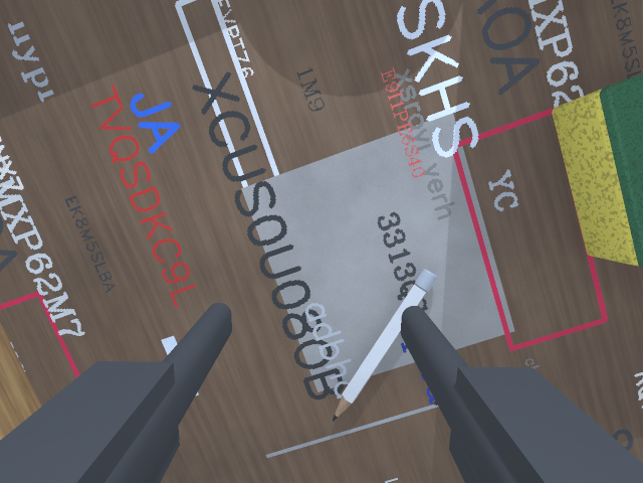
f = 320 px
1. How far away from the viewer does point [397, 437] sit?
~0.214 m
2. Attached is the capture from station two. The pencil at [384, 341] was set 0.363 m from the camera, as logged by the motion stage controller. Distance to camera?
0.363 m
